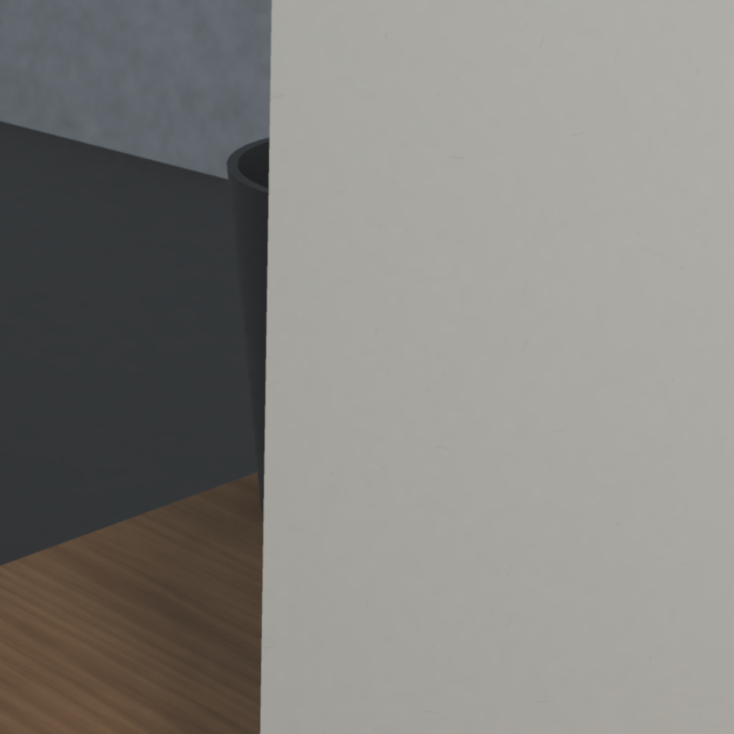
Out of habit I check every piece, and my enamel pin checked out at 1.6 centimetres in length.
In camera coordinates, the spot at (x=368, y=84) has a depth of 44.3 centimetres.
